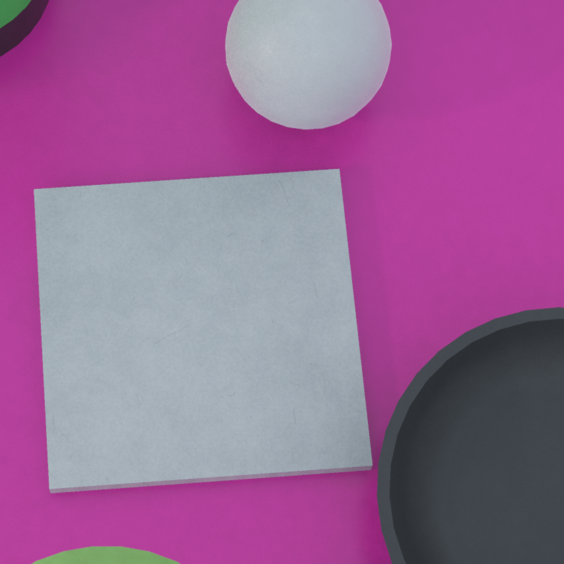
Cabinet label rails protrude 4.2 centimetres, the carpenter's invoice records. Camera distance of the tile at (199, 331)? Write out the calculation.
True size ≈ 8.0 cm
Opposite edges: (42, 341), (355, 318)
Apparent size = √((355 - 42)² + (341 - 318)²) = 314 px
Focal length ≈ 1870 px
Depth = focal length · true size / apparent size = 1870 · 8.0 / 314 = 47.6 cm
